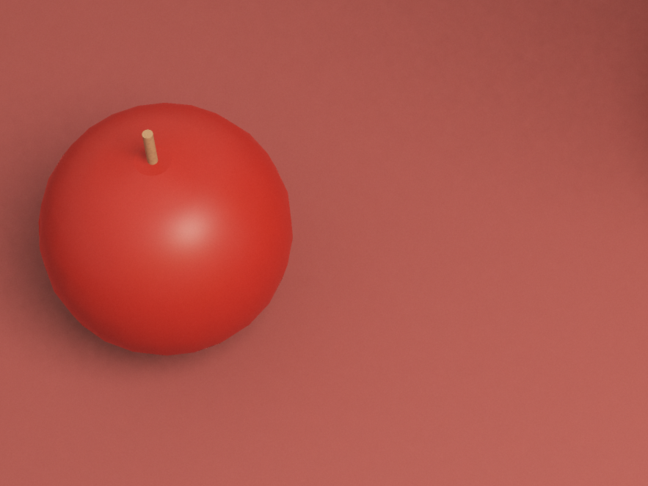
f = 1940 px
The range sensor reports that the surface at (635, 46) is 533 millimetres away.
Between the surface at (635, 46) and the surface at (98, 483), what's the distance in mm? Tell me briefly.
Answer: The 3D distance between the surface at (635, 46) and the surface at (98, 483) comes to 191 millimetres.
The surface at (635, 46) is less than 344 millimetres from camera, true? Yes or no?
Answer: no
